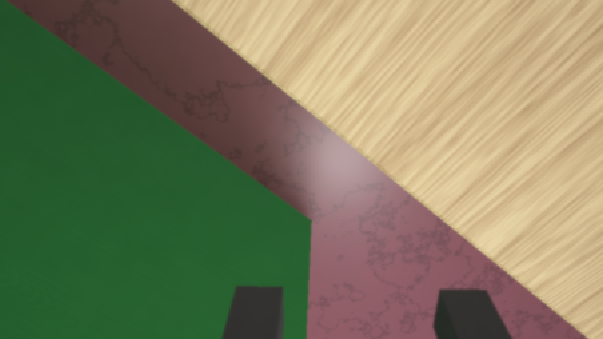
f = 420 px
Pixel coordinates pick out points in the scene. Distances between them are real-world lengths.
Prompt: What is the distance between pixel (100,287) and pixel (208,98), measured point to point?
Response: 18.8 inches

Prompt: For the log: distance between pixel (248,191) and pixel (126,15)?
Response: 15.7 inches

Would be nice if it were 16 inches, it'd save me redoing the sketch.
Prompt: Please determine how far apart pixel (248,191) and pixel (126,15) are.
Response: 15.7 inches

